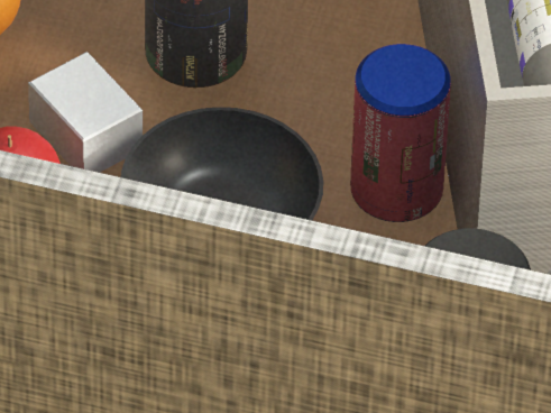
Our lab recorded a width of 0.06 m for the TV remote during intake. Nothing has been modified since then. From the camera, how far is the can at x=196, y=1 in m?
approximately 3.43 m
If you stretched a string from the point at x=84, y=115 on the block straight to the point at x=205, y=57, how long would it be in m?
approximately 0.11 m
